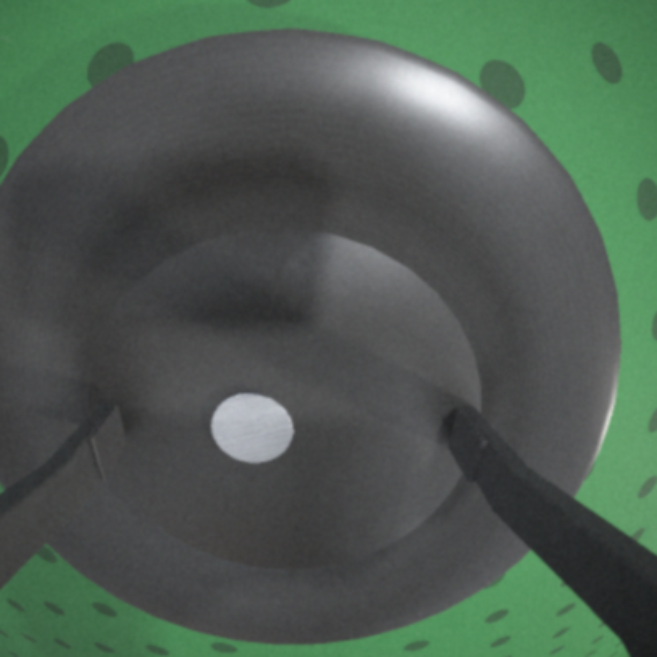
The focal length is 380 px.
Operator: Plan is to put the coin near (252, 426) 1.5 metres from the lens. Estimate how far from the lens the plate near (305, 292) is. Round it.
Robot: around 0.09 metres
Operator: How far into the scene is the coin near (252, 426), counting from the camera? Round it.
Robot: around 0.1 metres
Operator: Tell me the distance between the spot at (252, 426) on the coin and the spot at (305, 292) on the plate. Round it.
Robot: around 0.04 metres
